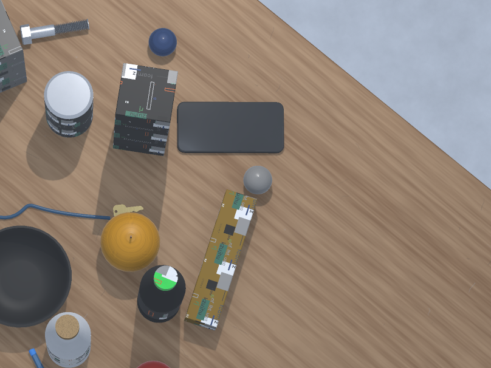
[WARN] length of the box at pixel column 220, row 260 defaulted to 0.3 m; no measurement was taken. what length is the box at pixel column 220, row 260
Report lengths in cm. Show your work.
Depth ≈ 252.5 cm
Opposite edges: (199, 325), (241, 194)
Span in pixels = √((241 - 199)² + (325 - 194)²) = 138 px
Focal length ≈ 1850 px
Physical span = depth · span in pixels / focal length = 252.5 · 138 / 1850 = 18.8 cm
